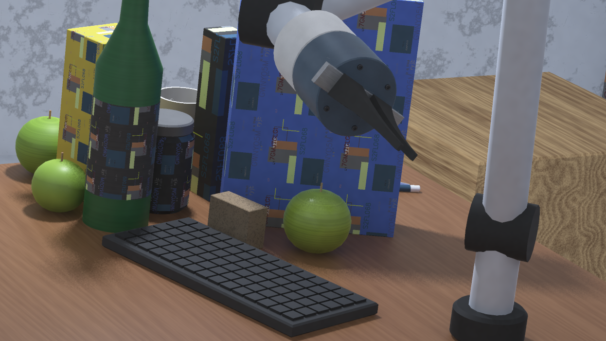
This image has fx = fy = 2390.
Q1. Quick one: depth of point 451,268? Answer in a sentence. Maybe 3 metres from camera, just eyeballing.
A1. Measured from the camera, point 451,268 is 2.72 metres away.

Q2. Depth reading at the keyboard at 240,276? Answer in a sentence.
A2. The keyboard at 240,276 has a depth from the camera of 2.58 metres.

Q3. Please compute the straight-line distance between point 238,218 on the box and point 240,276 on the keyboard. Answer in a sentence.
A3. Measured point to point, point 238,218 on the box and point 240,276 on the keyboard are 0.13 metres apart.

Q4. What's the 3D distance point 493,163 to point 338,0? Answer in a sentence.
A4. The vector from point 493,163 to point 338,0 has a length of 0.35 metres.

